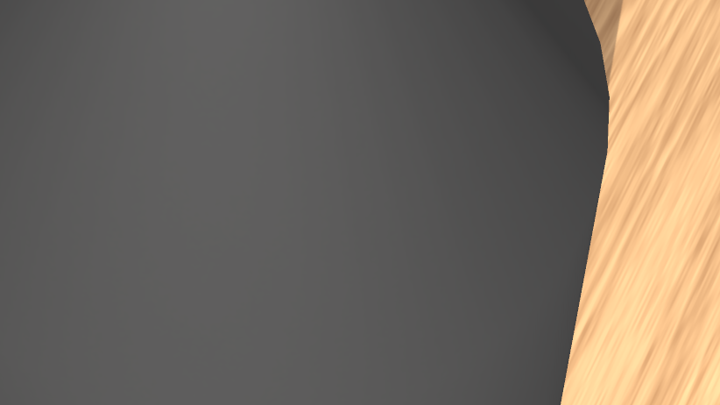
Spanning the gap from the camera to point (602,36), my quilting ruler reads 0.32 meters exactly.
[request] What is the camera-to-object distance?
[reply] The camera is 0.32 meters from point (602,36).
